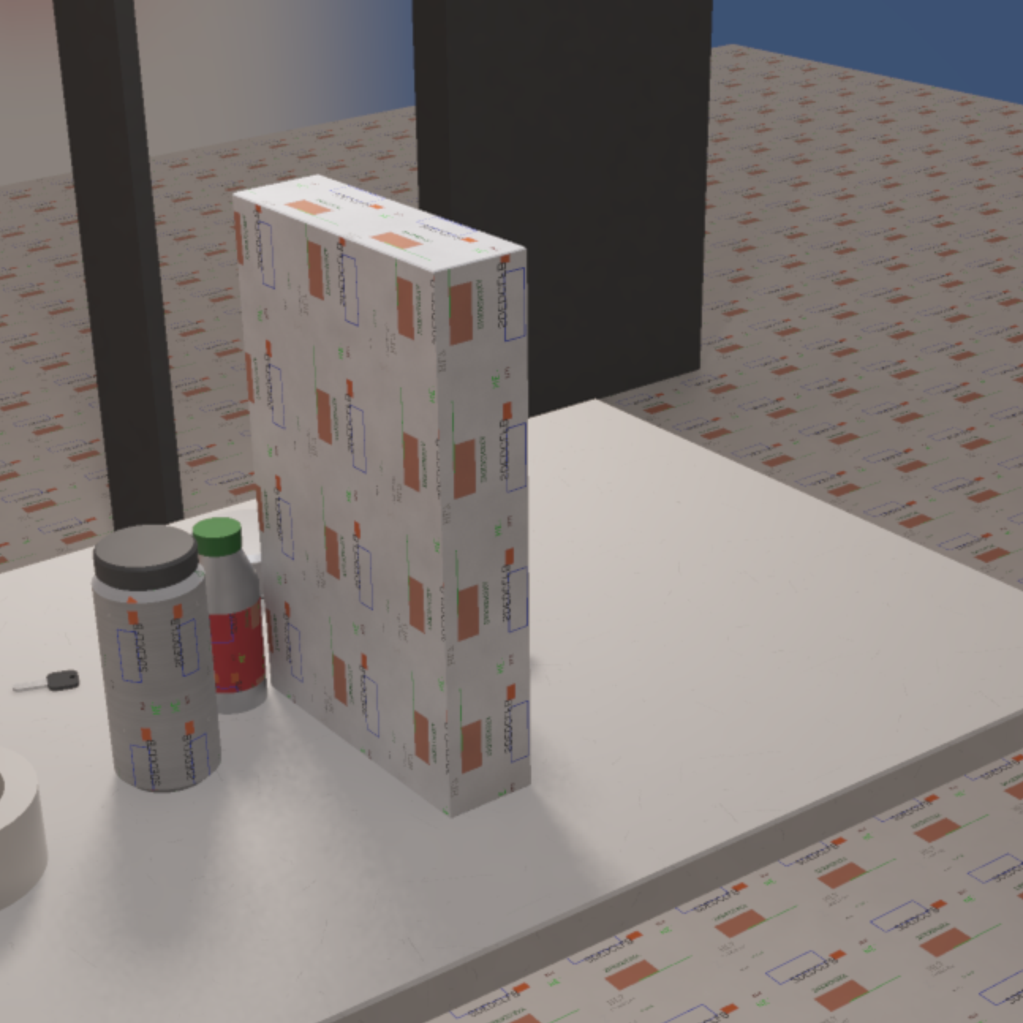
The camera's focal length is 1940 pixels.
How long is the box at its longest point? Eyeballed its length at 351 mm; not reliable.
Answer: The span of the box along its longest direction is 338 mm.
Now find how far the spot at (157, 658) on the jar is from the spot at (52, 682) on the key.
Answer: As the crow flies, the spot at (52, 682) on the key to the spot at (157, 658) on the jar is 187 mm.
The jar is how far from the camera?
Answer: The jar is at a depth of 1083 mm.
